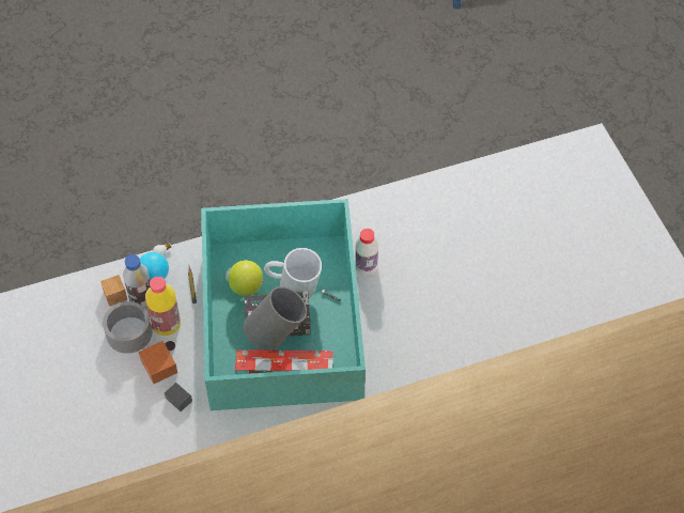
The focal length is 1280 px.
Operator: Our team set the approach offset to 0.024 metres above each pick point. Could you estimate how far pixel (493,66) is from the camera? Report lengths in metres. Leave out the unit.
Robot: 4.03
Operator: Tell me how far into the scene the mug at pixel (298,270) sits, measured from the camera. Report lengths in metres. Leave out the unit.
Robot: 2.6
